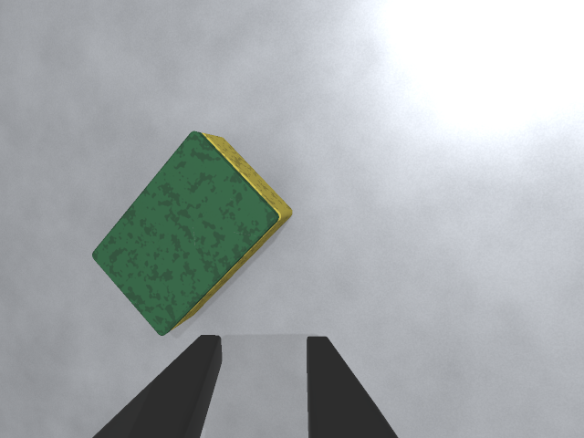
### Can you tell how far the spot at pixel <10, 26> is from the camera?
22.8 cm

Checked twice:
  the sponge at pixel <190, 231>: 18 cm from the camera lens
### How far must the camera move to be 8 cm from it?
10 cm

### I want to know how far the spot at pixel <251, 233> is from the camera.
17.2 cm

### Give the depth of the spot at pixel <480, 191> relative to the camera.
17.4 cm

